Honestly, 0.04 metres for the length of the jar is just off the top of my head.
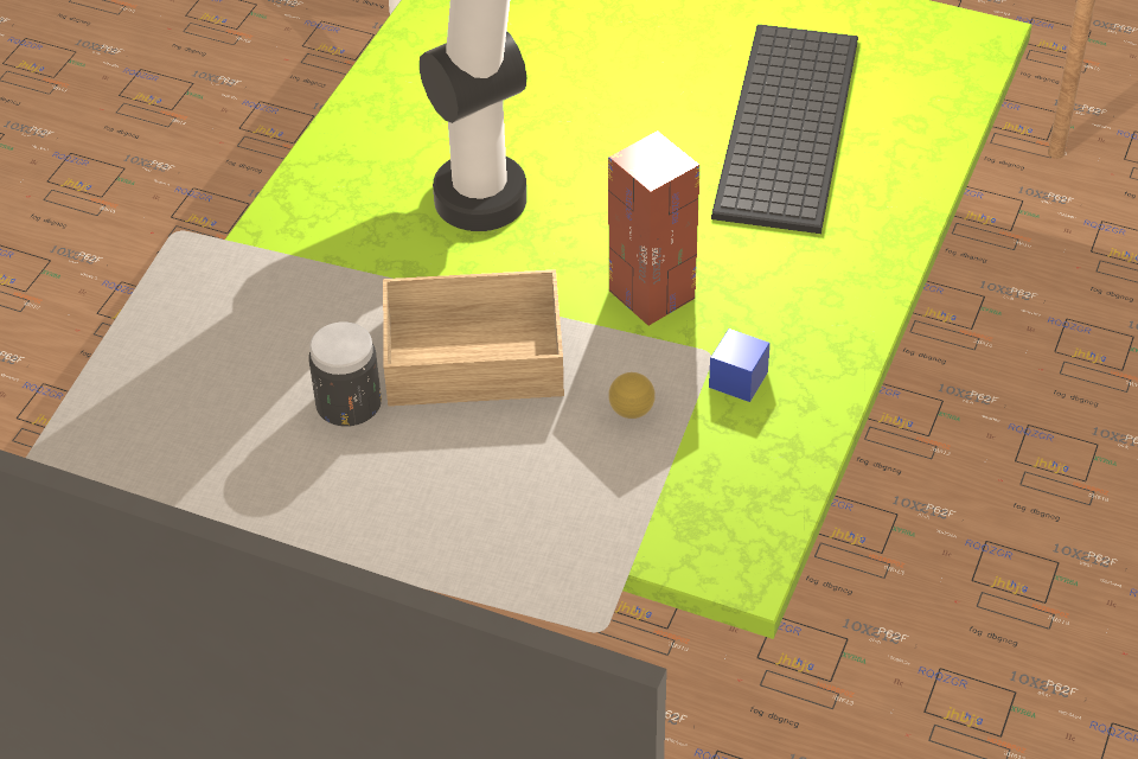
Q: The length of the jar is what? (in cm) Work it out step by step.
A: Depth ≈ 236.9 cm
Edge pixels: (338, 322), (351, 424)
Span in the image = √((351 - 338)² + (424 - 322)²) = 103 px
Focal length ≈ 2210 px
True span = depth × span in the image / focal length = 236.9 × 103 / 2210 = 11.0 cm
